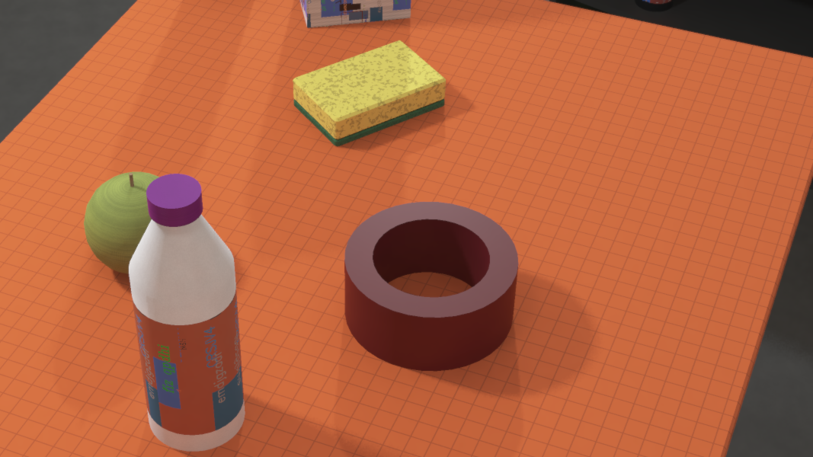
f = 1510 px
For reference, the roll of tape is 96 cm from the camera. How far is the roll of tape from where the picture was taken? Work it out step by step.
Depth = 96.0 cm (given)
Answer: 96.0 cm
